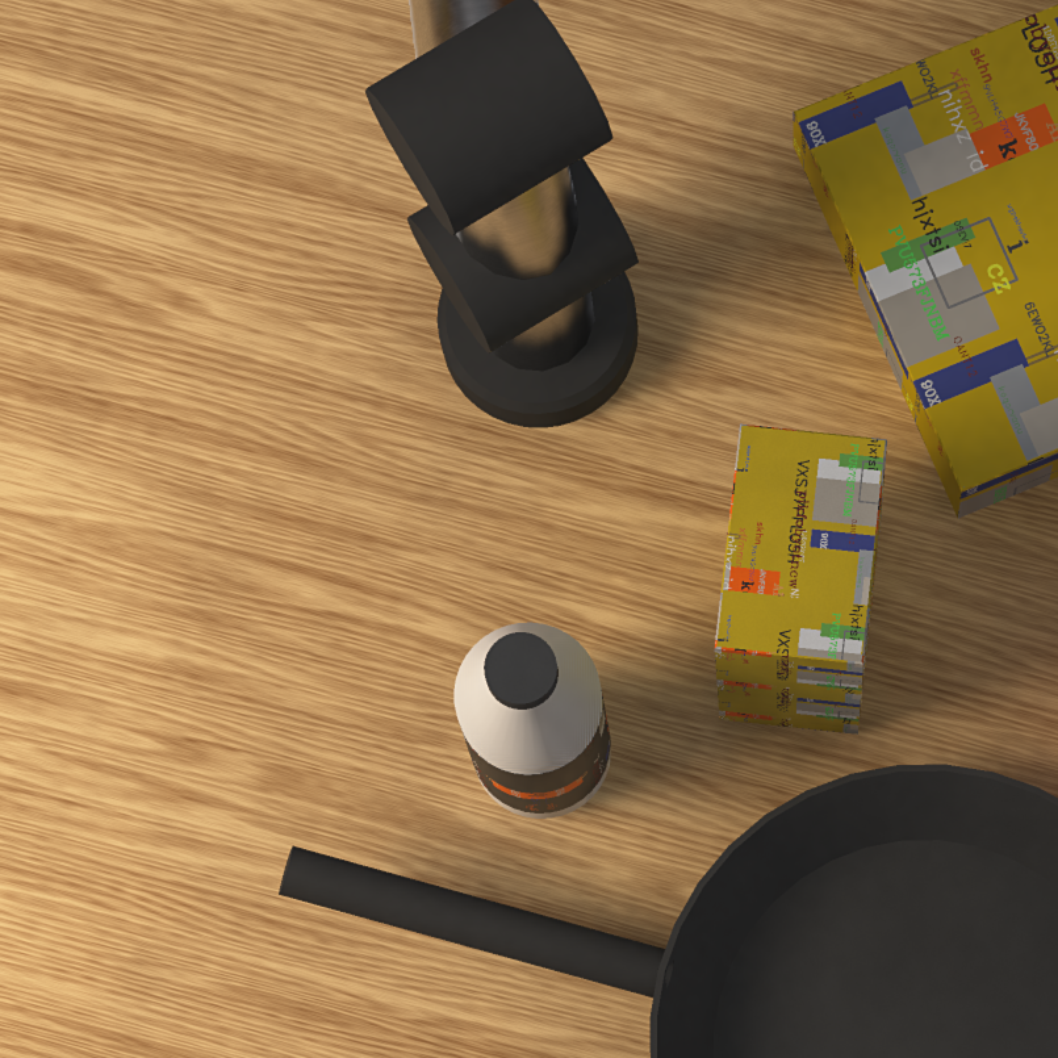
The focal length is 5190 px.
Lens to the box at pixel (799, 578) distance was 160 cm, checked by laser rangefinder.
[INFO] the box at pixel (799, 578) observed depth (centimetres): 160
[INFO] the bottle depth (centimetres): 159
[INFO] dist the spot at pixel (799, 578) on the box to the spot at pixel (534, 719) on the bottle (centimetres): 9
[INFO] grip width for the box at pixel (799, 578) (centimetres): 5
